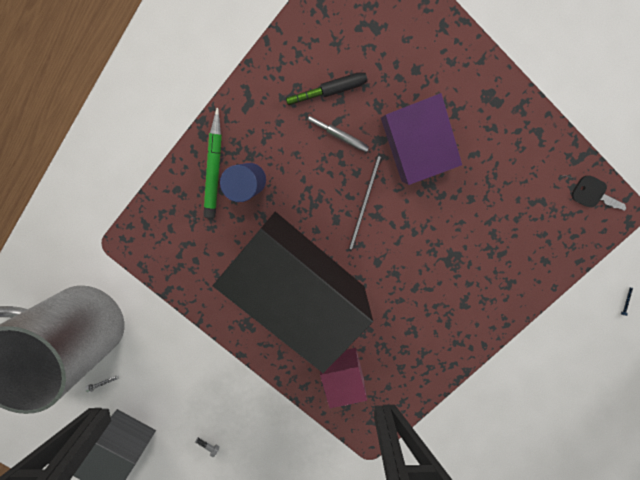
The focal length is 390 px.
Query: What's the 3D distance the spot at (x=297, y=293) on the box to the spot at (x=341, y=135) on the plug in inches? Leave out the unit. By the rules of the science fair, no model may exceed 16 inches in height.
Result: 5.2
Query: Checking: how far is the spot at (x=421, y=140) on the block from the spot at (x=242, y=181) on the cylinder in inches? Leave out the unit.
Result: 5.4
